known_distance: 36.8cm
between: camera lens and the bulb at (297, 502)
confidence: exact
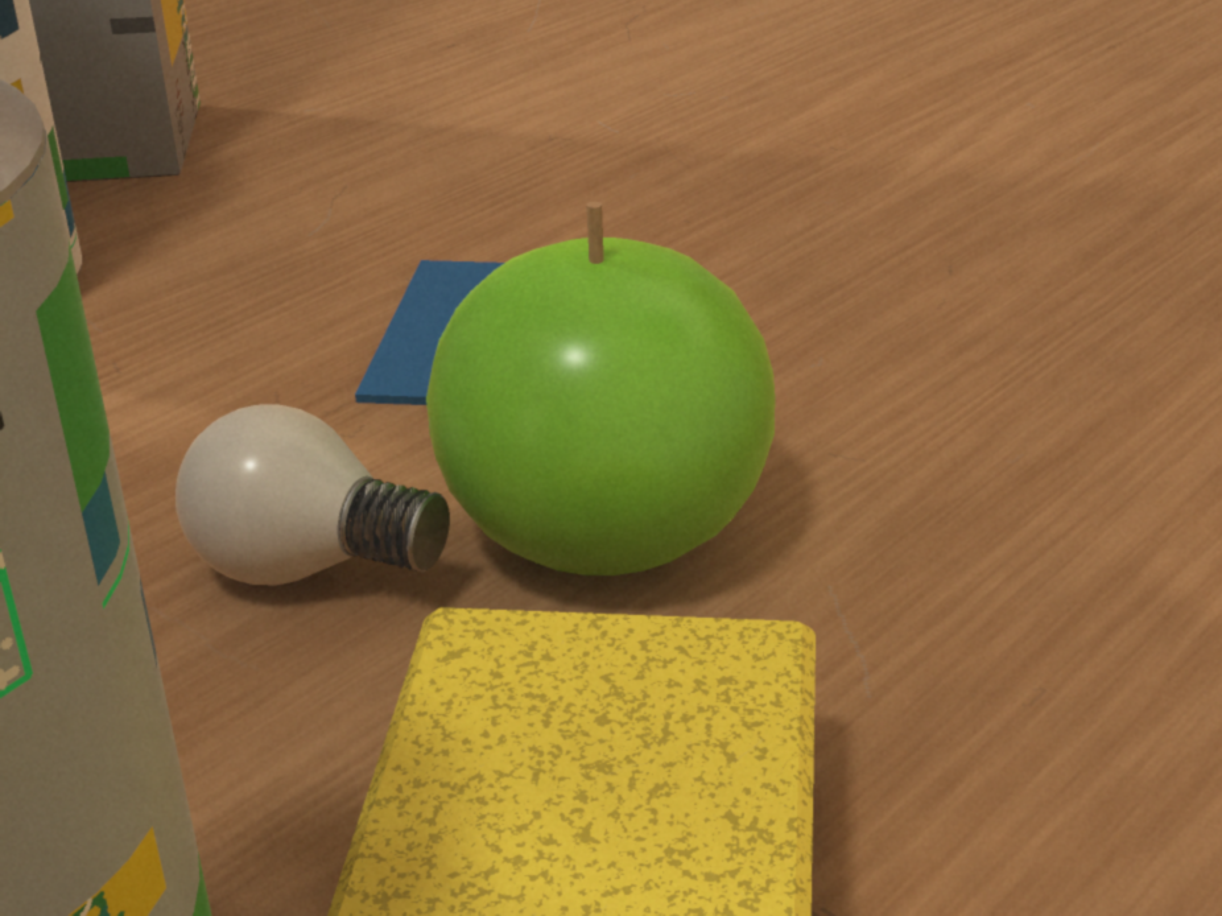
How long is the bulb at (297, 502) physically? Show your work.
Depth = 36.8 cm (as stated)
Edges: (176, 494), (440, 494)
Size in pixels = 440 − 176 = 264 px
Focal length ≈ 1750 px
Real size = depth × size in pixels ÷ focal length = 36.8 × 264 ÷ 1750 = 5.6 cm
